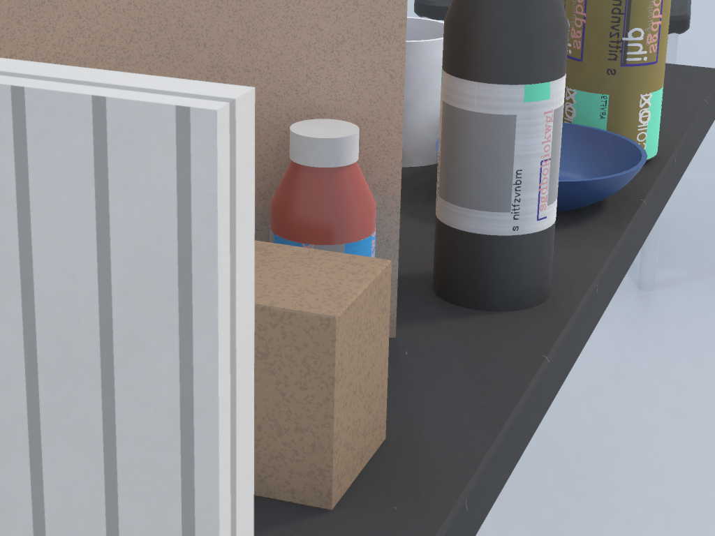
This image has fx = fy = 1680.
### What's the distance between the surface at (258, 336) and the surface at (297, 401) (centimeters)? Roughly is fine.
roughly 3 cm

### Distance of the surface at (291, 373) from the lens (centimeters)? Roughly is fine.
roughly 62 cm

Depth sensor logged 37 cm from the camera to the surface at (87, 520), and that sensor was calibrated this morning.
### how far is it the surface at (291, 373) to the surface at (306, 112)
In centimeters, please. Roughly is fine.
roughly 16 cm

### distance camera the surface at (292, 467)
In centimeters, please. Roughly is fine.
roughly 61 cm

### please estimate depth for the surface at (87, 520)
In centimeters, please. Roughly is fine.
37 cm

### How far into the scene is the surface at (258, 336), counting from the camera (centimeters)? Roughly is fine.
roughly 59 cm

